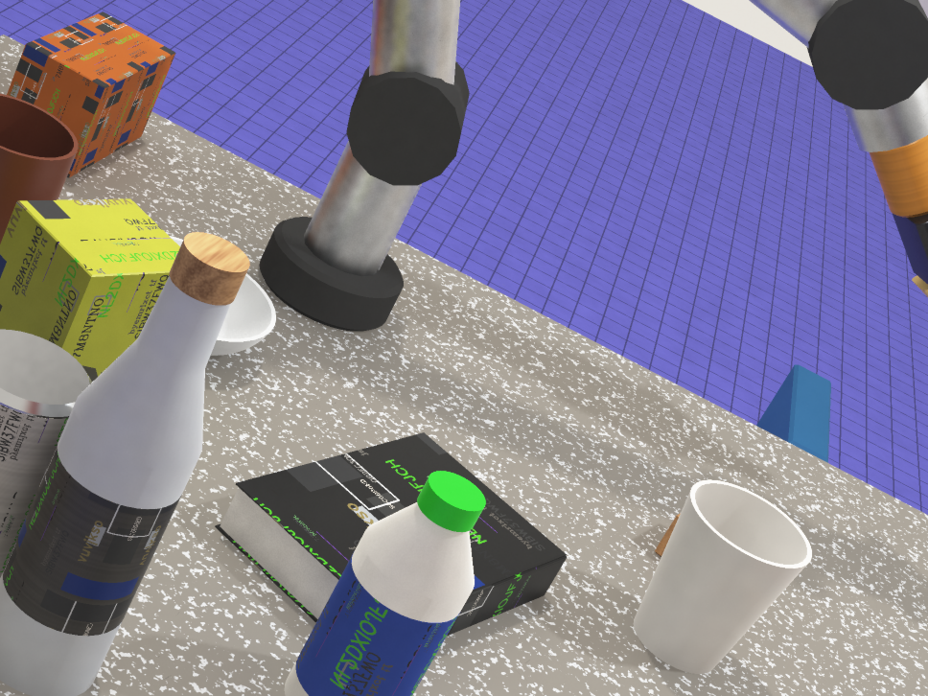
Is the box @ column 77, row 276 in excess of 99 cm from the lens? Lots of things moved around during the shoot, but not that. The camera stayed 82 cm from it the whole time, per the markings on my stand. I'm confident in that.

No

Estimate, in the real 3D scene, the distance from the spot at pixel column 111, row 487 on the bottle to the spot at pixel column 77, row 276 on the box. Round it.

19 cm

